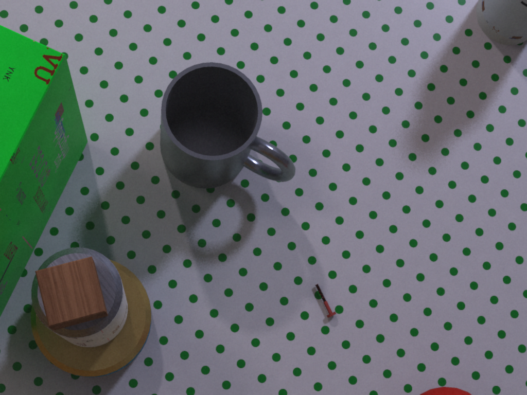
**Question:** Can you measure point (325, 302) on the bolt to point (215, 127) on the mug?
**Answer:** around 159 mm

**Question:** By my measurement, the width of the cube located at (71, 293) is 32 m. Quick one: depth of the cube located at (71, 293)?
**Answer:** around 574 mm

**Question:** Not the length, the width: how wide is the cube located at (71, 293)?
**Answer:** That 32 m doesn't fit this picture. I'd estimate 32 mm.

